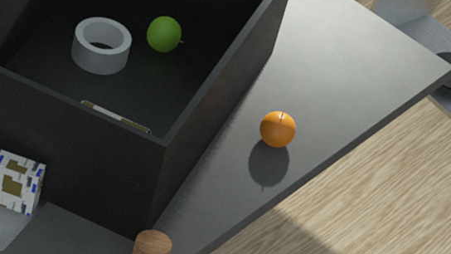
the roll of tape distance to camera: 12 ft
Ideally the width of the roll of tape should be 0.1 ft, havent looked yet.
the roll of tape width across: 0.3 ft
